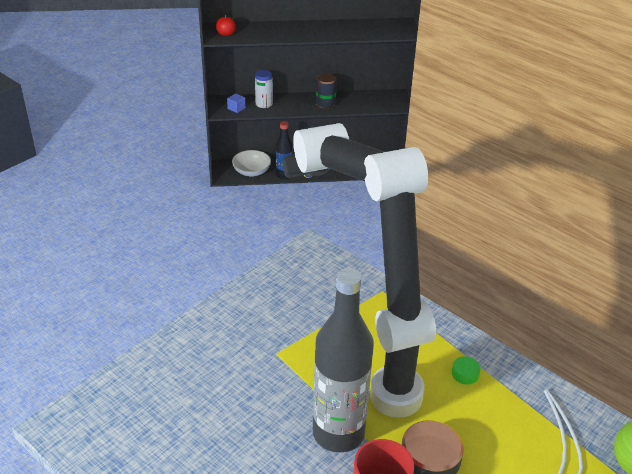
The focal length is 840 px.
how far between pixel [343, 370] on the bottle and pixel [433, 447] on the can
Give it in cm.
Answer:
The distance is about 19 centimeters.
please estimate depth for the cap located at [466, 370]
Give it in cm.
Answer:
It's roughly 129.1 centimeters from the lens.
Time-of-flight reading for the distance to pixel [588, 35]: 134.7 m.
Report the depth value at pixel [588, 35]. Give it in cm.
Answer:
134.7 m can't be right. It looks like about 134.7 centimeters.
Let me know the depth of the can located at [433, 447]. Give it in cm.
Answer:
The depth is 115.8 centimeters.
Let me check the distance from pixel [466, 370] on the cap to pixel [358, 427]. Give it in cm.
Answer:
My estimate is 21.8 centimeters.
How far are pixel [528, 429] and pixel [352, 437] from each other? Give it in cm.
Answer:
Around 26.3 centimeters.
